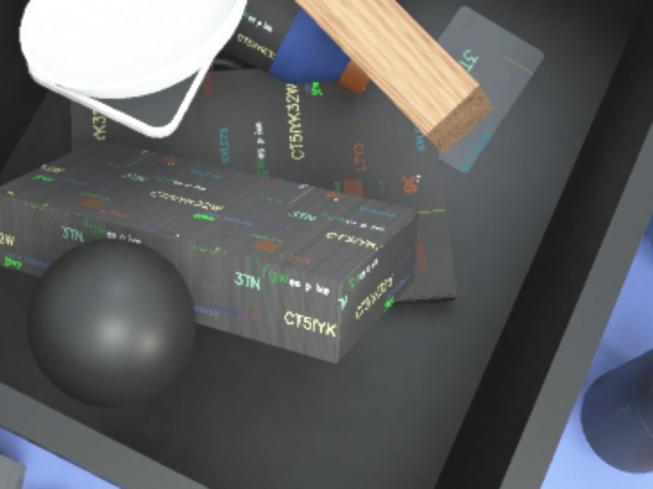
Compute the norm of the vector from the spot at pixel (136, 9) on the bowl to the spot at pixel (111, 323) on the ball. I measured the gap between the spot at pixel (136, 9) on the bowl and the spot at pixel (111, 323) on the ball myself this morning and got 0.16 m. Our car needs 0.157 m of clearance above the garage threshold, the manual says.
From the spot at pixel (136, 9) on the bowl to the spot at pixel (111, 323) on the ball it is 0.16 m.
